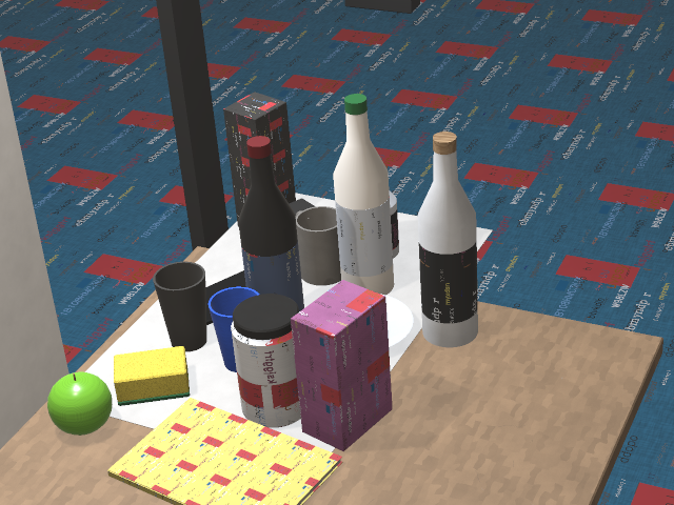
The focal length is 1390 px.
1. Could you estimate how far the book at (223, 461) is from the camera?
170 centimetres.
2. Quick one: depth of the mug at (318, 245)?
199 centimetres.
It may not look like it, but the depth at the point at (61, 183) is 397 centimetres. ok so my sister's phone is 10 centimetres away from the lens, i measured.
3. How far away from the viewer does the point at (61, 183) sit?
397 centimetres.
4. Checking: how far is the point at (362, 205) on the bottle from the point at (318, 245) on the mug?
12 centimetres.
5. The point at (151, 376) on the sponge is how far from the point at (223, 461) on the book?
17 centimetres.
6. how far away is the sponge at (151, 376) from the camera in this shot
180 centimetres.
